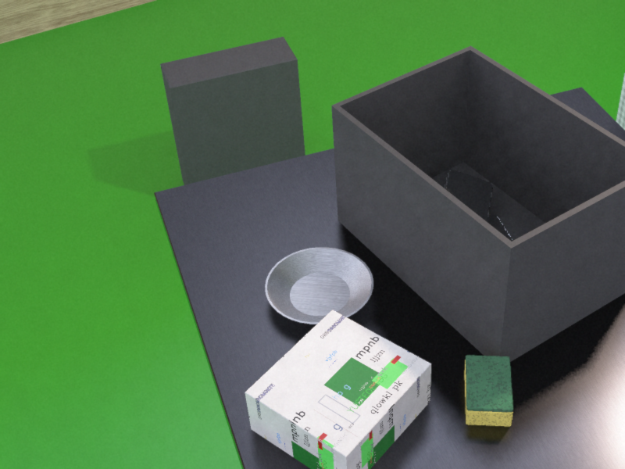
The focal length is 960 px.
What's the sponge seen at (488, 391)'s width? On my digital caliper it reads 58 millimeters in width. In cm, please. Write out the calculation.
Physical size ≈ 5.8 cm (as stated)
So the width is 5.8 cm.
